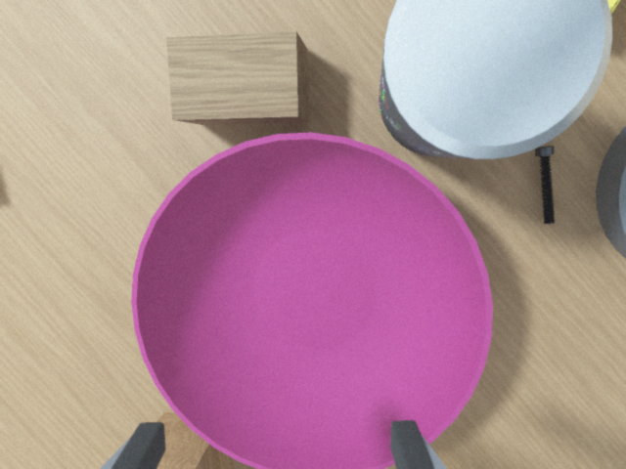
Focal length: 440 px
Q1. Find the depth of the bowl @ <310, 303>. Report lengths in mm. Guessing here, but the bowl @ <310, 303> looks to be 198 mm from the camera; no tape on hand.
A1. Roughly 276 mm

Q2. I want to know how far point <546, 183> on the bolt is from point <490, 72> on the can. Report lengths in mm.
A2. Roughly 137 mm

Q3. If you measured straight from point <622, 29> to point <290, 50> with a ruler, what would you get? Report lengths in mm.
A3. Roughly 174 mm

